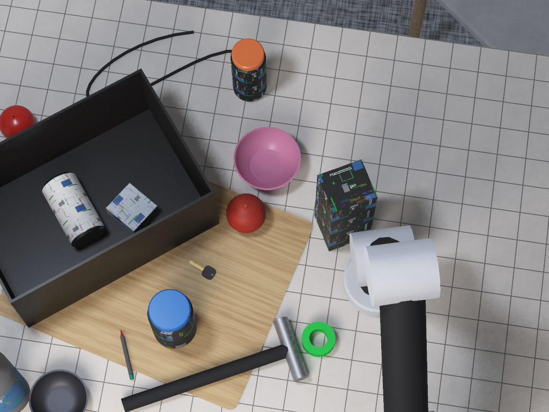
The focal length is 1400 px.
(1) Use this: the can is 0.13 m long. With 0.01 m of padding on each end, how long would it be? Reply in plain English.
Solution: It works out to 0.15 m.
